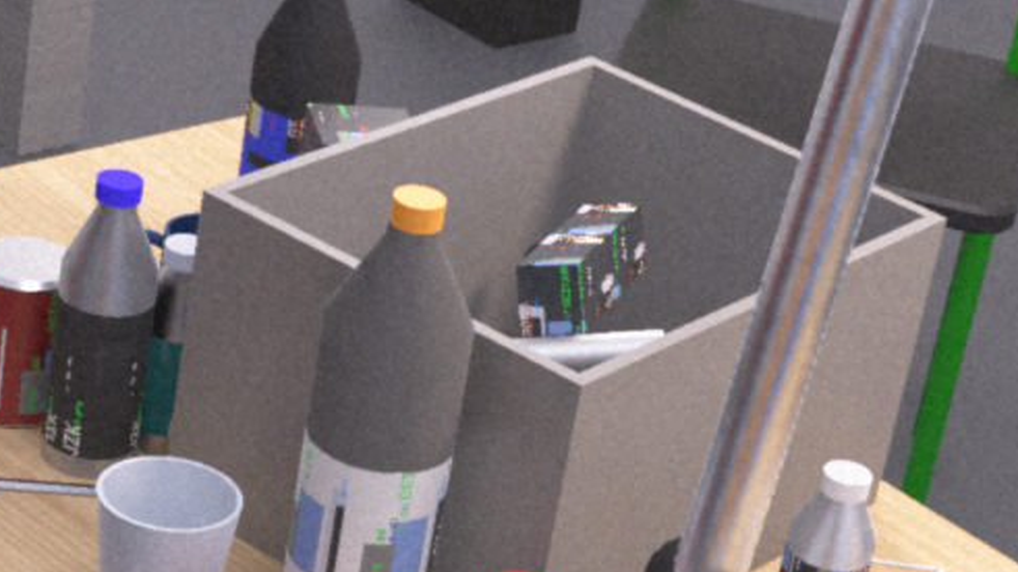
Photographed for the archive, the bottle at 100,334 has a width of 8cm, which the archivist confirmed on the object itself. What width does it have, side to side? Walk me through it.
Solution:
Actual size = 8.0 cm (as stated)
Answer: 8.0 cm
